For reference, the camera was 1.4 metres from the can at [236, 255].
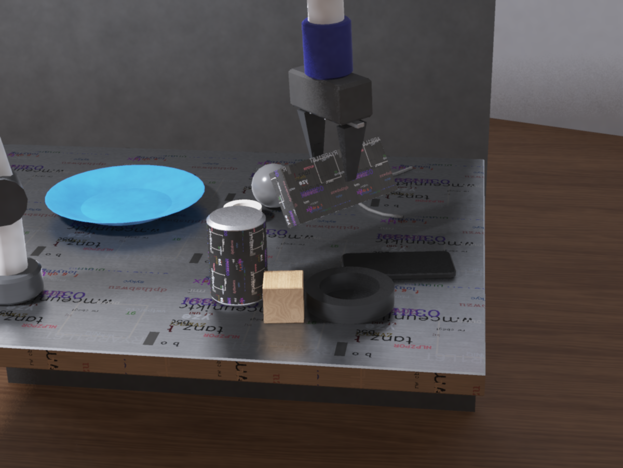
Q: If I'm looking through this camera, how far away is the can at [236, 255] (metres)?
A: 1.4 metres.
